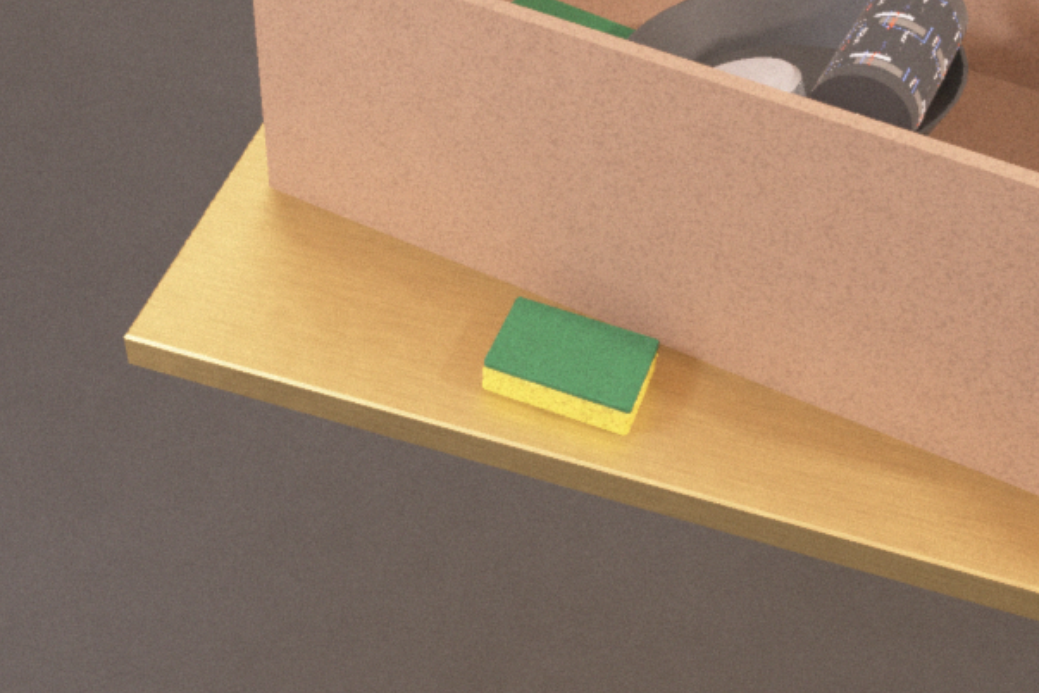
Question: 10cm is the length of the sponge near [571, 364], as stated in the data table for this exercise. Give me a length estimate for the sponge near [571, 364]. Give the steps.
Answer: Real span = 10.0 cm (from the question)
So the length is 10.0 cm.
